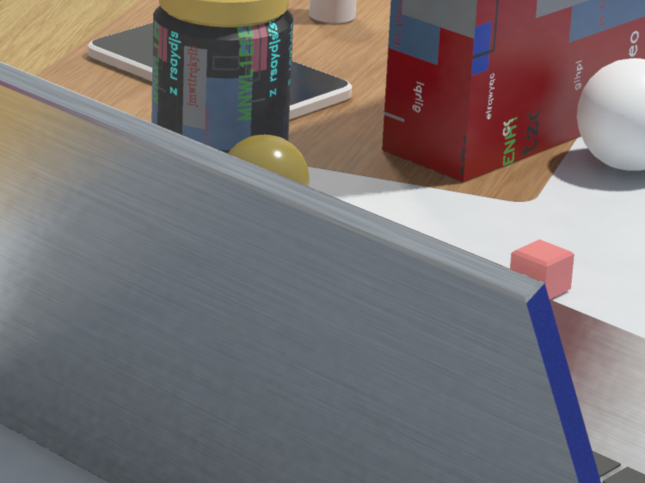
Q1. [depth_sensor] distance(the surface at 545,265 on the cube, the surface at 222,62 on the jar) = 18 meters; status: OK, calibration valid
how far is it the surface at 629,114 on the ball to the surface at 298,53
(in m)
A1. 0.242 meters.

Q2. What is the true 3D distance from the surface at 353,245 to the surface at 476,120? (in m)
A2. 0.545 meters.

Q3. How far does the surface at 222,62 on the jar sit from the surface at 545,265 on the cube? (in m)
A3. It looks closer to 0.195 meters, so I'd double-check that 18 meters.

